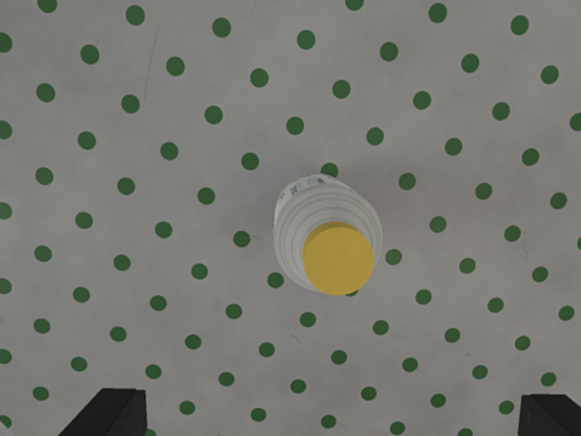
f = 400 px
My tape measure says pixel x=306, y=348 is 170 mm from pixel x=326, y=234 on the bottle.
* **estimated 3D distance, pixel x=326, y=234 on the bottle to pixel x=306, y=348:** 170 mm
